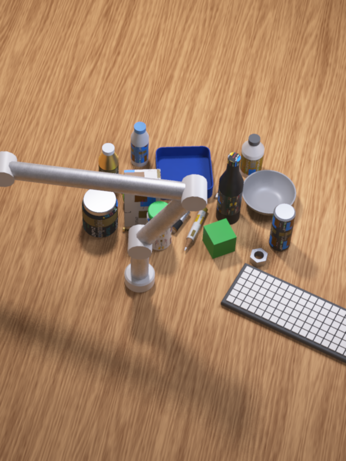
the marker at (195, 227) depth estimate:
3.1 meters.
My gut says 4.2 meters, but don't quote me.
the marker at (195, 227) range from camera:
3.1 meters.
